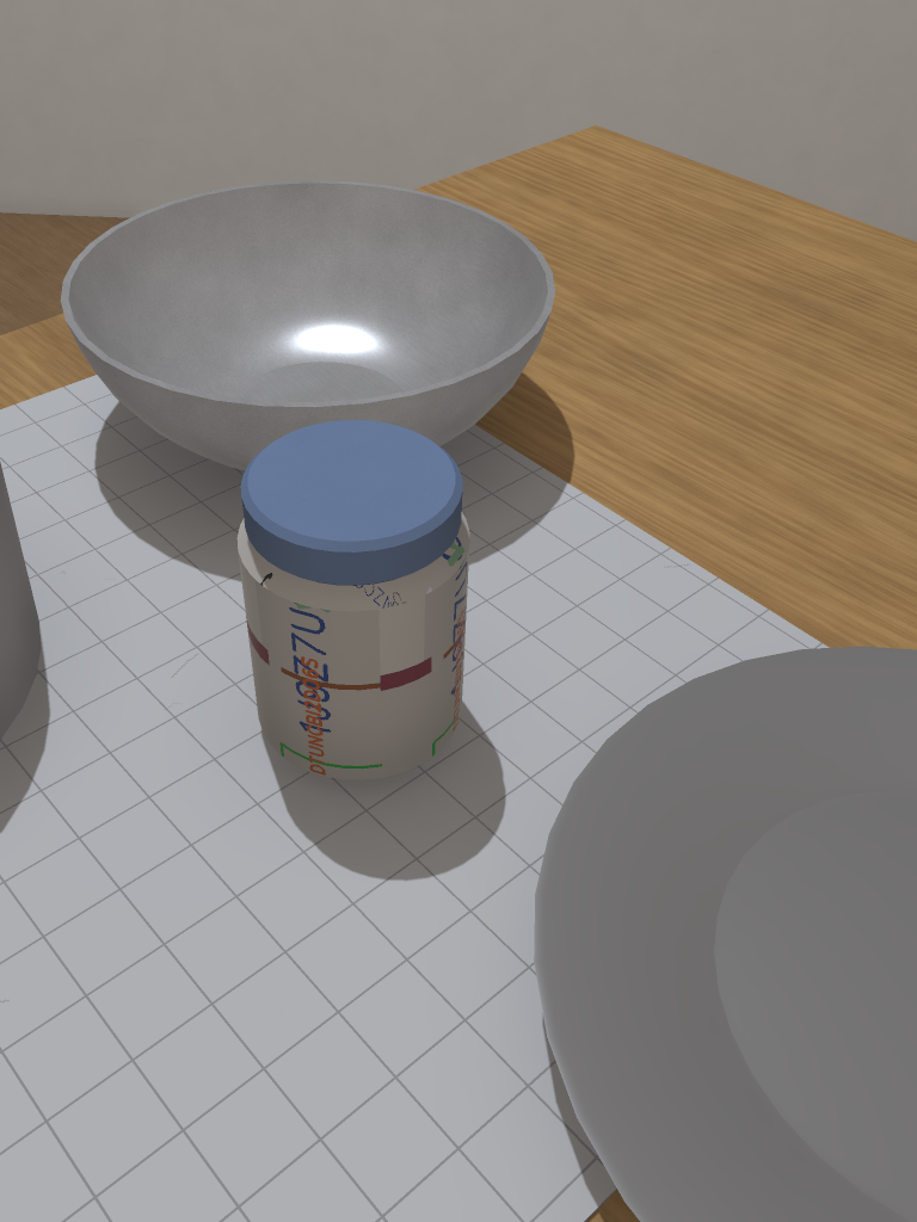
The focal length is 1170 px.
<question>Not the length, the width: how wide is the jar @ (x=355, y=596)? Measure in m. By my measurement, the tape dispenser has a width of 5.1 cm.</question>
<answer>0.063 m</answer>
